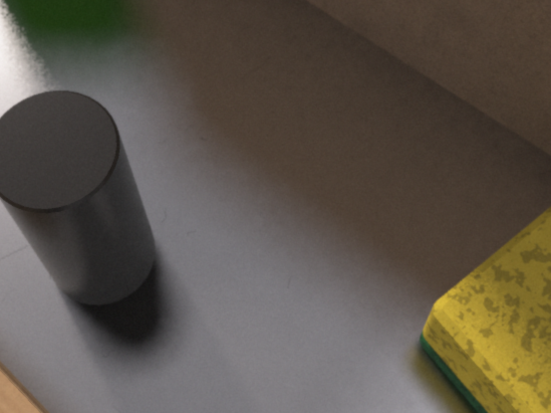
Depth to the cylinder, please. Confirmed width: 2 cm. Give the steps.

Actual size ≈ 2.0 cm, as given
Endpoints: (22, 232), (128, 162)
Size in the image = √((128 − 22)² + (232 − 162)²) = 127 px
Focal length ≈ 970 px
Distance = focal length × actual size / size in the image = 970 × 2.0 / 127 = 15.3 cm
